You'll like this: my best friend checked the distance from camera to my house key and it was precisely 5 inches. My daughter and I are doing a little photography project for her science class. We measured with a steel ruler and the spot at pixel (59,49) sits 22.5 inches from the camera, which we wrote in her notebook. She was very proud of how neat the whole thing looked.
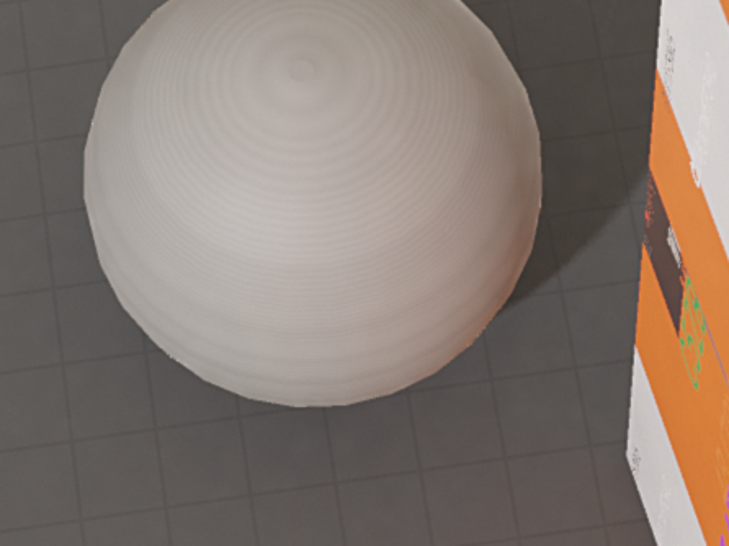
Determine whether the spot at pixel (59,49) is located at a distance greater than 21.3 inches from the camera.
yes
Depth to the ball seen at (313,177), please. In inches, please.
19.4 inches
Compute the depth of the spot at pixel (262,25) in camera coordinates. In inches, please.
19.7 inches
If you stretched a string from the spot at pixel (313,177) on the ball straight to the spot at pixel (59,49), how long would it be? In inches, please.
3.6 inches
